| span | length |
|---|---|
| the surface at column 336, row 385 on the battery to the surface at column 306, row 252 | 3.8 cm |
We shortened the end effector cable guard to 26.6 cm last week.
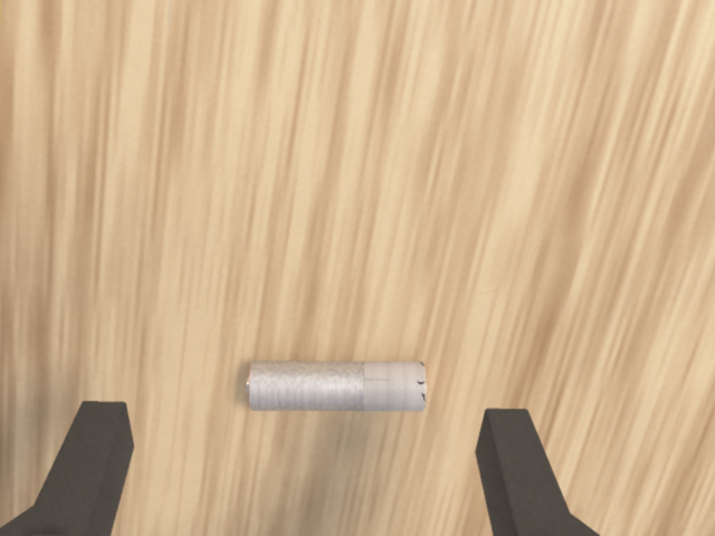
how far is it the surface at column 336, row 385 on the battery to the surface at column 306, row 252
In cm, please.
3.8
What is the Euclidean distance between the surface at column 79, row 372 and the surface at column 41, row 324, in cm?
1.8
